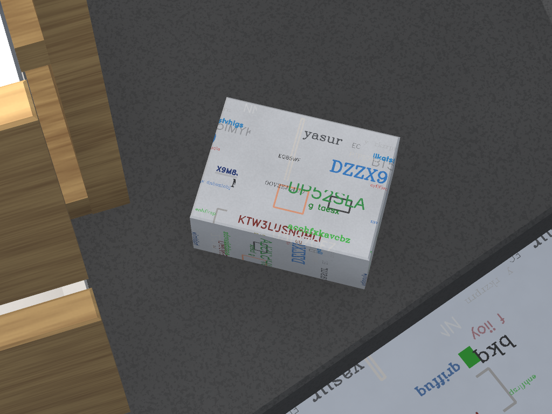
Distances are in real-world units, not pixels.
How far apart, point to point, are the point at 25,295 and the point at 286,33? 0.255 meters.
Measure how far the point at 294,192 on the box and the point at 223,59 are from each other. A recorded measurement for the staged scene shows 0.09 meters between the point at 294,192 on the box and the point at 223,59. 0.09 meters.
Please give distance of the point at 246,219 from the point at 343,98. 0.088 meters.
